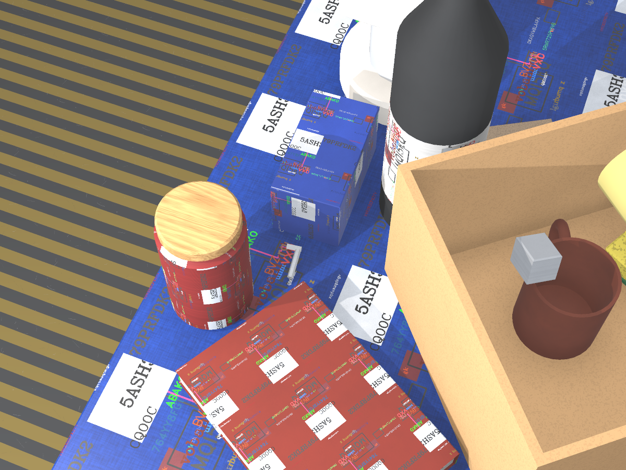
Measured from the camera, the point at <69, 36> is 194.5 centimeters away.
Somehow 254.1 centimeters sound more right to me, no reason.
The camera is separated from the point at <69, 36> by 194.5 centimeters.
